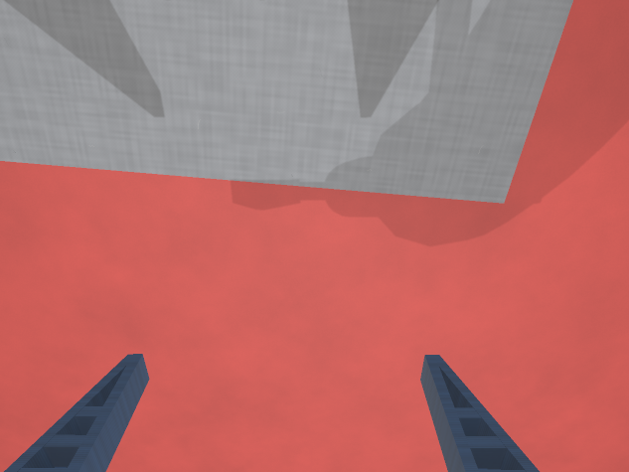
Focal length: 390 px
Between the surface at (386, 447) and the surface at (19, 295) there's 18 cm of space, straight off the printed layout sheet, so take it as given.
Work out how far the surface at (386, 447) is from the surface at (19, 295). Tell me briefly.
Straight-line distance, the surface at (386, 447) to the surface at (19, 295): 18 cm.

